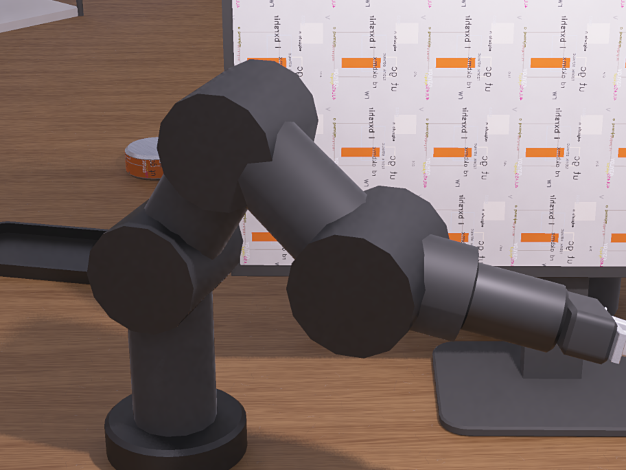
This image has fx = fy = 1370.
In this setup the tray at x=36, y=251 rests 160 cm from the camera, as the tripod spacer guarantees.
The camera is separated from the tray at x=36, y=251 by 160 cm.
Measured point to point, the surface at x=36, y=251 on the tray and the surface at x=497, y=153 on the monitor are 64 cm apart.
